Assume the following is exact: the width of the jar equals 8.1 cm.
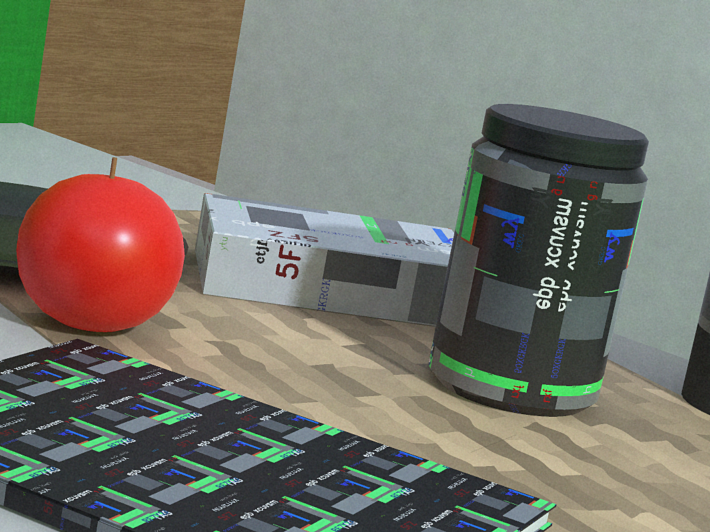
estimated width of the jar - 8.1 cm
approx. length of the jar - 14.5 cm
